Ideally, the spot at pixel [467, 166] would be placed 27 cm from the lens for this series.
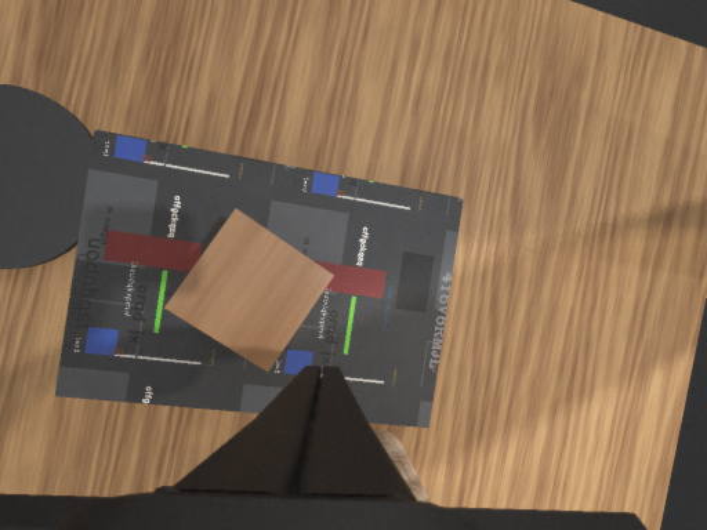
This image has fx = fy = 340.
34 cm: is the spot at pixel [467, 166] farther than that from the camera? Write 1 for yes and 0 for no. 0
